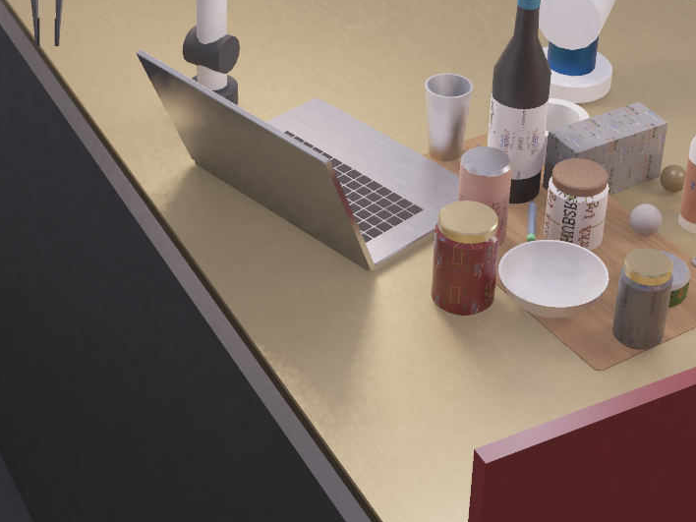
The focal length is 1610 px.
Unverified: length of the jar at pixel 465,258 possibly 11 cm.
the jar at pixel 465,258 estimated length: 14 cm
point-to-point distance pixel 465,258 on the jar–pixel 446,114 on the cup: 34 cm
